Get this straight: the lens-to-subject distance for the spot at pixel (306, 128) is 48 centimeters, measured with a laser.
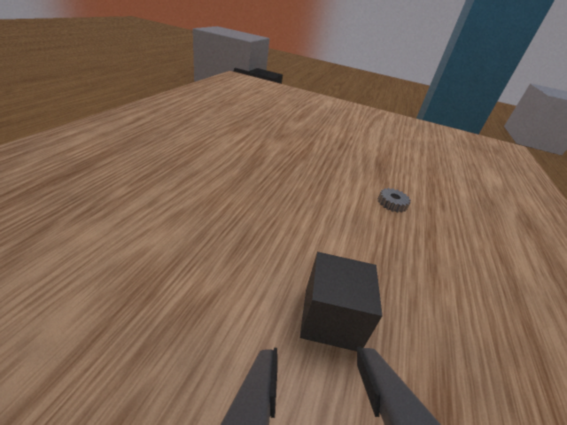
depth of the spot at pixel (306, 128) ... 48 centimeters
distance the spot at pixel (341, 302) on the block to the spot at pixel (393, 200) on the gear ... 18.8 centimeters
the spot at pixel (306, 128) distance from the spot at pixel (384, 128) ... 15.4 centimeters
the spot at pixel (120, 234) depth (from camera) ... 24 centimeters
